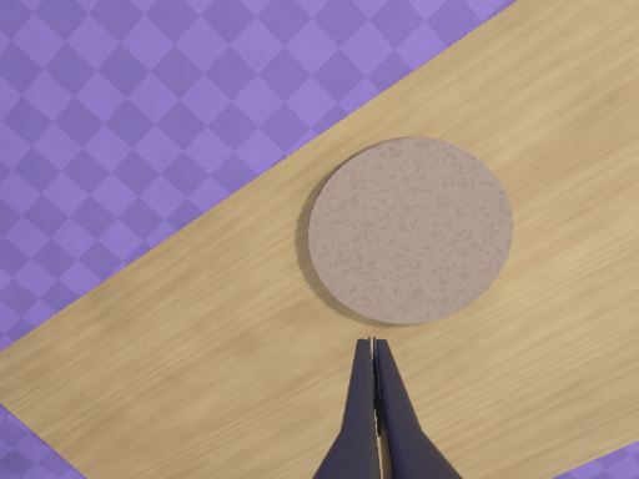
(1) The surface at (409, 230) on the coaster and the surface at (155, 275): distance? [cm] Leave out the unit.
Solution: 11.8
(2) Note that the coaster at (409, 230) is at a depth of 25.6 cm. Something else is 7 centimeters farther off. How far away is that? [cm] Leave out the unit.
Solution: 32.6
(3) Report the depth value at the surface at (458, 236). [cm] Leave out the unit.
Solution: 25.7
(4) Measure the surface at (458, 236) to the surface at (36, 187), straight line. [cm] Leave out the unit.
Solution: 18.4
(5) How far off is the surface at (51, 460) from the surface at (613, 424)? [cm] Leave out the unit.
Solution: 30
